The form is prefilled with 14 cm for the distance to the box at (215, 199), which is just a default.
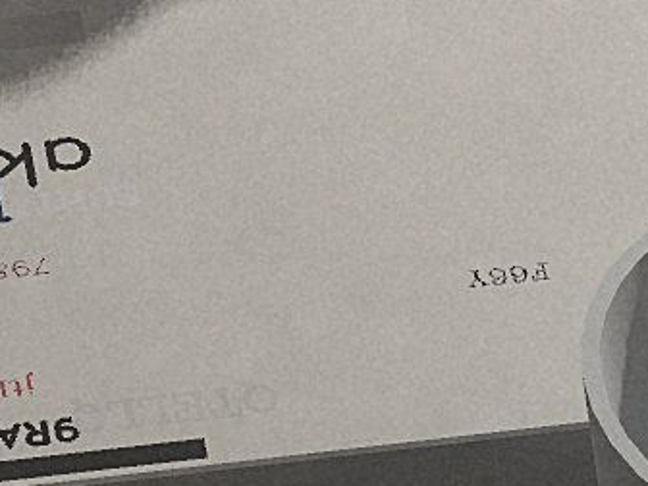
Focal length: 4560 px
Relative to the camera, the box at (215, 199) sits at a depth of 83.6 cm.
